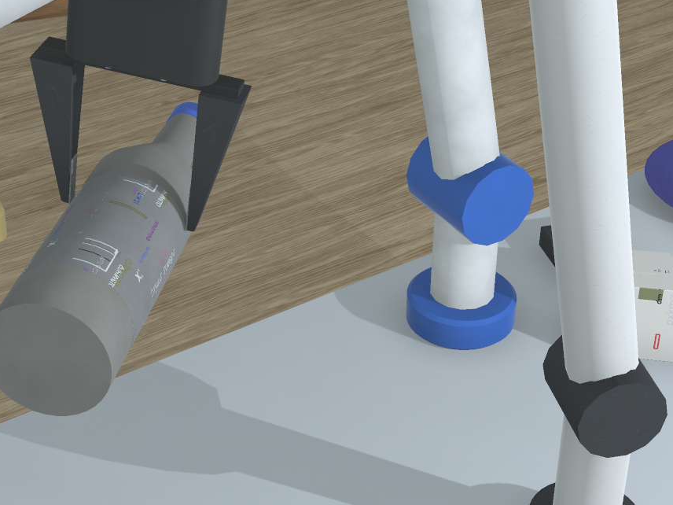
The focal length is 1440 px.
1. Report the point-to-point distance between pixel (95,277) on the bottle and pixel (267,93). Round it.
~2.57 meters.
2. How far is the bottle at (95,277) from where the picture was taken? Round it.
~0.81 meters.
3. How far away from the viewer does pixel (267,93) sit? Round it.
~3.35 meters.
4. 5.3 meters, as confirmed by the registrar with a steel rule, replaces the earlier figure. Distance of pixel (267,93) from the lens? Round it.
5.3 meters.
